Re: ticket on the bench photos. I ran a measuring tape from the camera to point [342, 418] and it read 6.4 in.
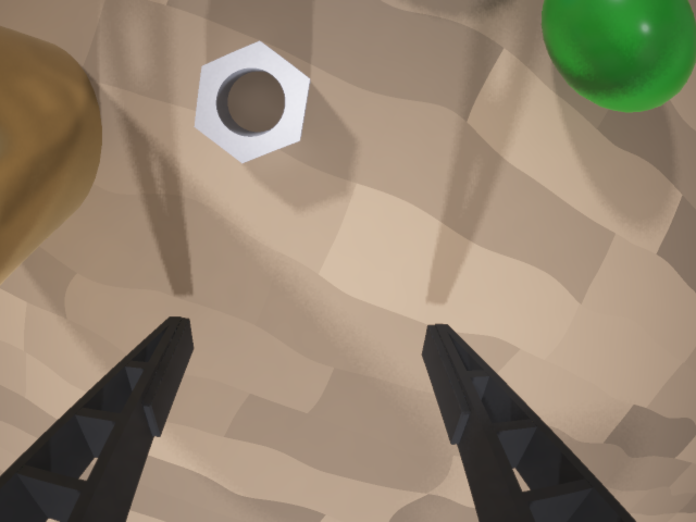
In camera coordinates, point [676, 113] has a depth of 4.8 in.
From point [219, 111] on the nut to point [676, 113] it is 6.6 in.
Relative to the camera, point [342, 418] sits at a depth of 6.4 in.
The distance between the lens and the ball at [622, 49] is 3 in.
